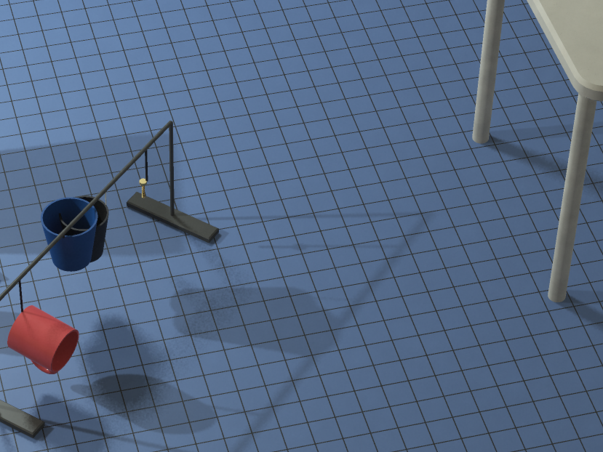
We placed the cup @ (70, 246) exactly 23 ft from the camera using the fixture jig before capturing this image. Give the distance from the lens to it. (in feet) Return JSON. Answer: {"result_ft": 23}
